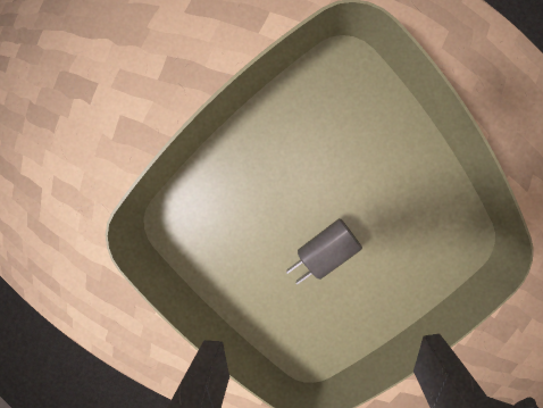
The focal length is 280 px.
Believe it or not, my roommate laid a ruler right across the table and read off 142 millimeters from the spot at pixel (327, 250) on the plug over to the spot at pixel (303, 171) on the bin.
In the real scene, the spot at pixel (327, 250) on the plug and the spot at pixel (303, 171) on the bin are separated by 142 millimeters, point to point.
